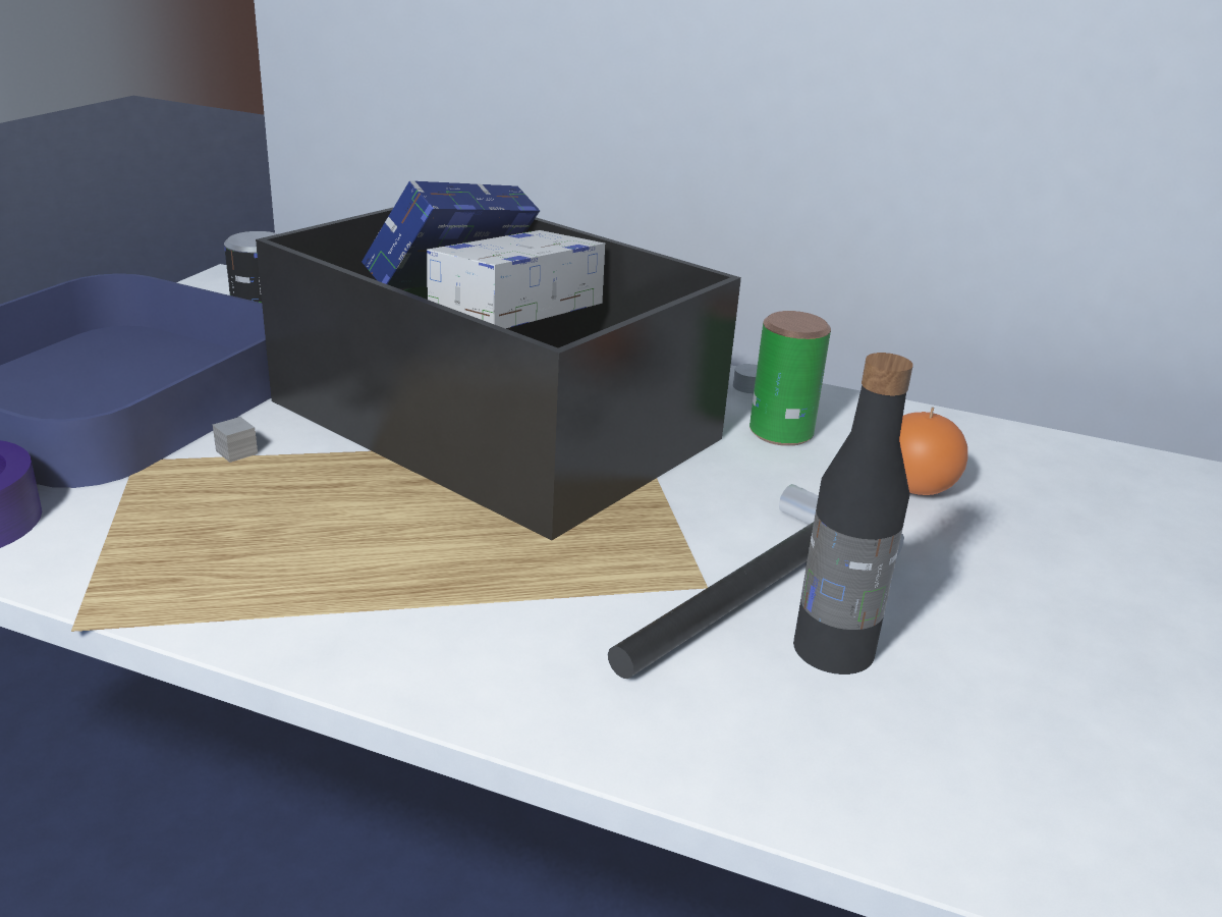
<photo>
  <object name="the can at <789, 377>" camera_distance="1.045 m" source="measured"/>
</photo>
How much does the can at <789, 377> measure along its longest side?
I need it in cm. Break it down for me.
Distance = 104.5 cm (given)
Endpoints: (780, 445), (799, 312)
Apparent size = √((799 - 780)² + (445 - 312)²) = 134 px
Focal length ≈ 1090 px
Actual size = distance · apparent size / focal length = 104.5 · 134 / 1090 = 12.8 cm
